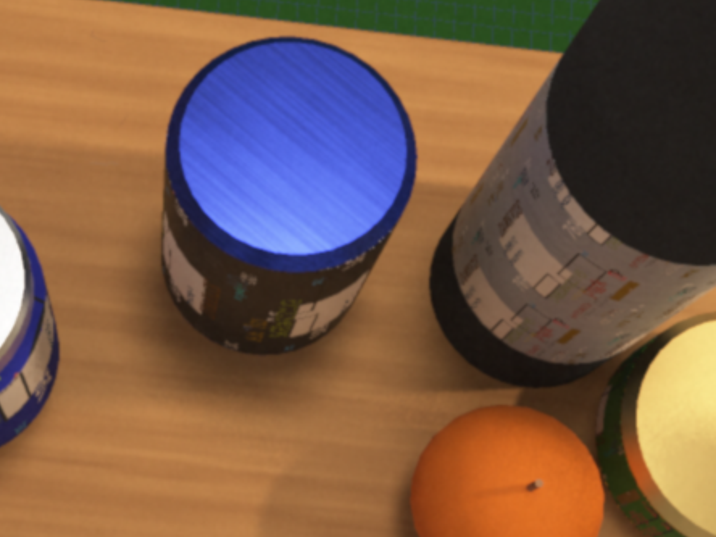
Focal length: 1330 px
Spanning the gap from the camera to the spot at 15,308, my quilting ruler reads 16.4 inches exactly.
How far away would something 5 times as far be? That would be 82 inches.
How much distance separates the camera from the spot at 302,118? The camera is 17 inches from the spot at 302,118.
